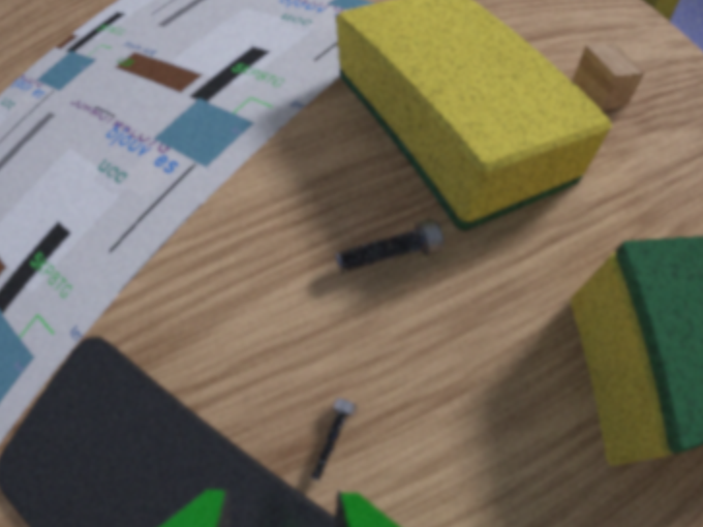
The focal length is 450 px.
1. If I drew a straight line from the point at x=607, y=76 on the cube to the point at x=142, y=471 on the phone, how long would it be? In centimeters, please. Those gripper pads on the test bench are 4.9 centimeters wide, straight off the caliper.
25.6 centimeters
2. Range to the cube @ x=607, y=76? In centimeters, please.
Depth: 18.6 centimeters.
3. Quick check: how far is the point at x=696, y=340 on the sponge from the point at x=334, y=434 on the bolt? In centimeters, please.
roughly 11.1 centimeters
